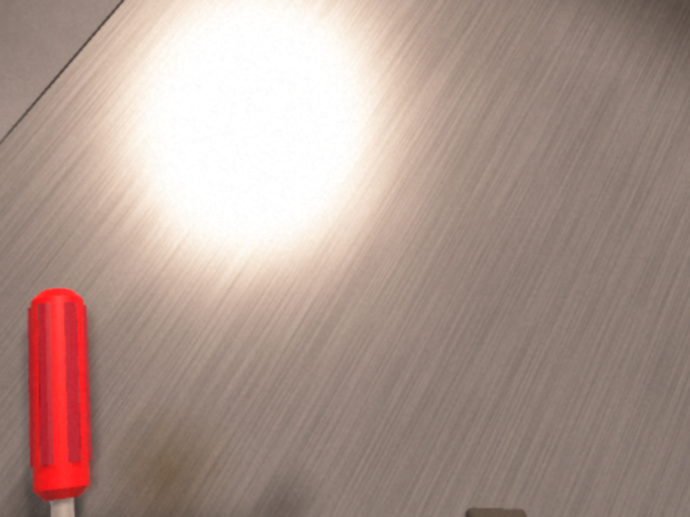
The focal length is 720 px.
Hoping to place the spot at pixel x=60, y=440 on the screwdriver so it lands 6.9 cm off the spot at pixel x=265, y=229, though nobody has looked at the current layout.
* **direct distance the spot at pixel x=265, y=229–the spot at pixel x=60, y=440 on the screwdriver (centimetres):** 9.7
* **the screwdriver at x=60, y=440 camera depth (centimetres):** 20.6
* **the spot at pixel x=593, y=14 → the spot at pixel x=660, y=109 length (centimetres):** 5
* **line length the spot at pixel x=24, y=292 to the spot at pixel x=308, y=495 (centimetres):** 11.4
